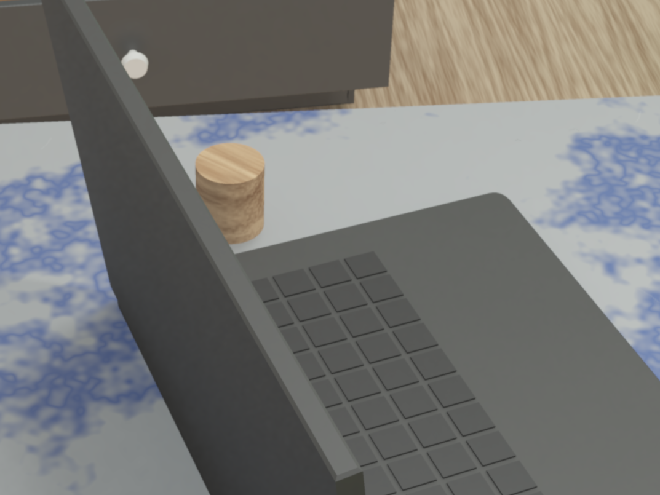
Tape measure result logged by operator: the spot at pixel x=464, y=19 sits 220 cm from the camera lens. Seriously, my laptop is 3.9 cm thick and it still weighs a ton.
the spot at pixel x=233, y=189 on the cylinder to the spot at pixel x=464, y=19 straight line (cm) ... 144.7
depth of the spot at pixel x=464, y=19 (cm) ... 220
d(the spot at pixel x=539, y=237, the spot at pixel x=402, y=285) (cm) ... 8.3
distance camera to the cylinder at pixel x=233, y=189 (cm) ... 80.1
